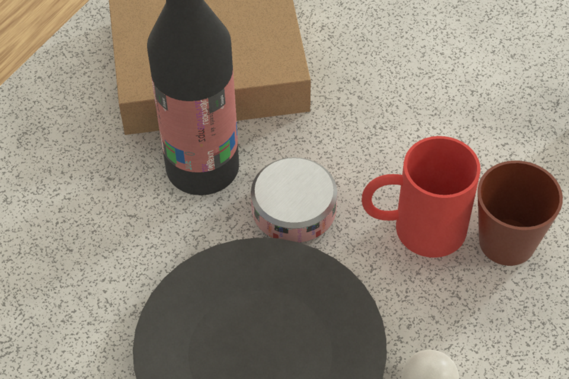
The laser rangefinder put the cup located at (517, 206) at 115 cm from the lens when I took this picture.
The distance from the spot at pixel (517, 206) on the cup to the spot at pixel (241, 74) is 31 cm.
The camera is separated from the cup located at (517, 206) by 115 cm.
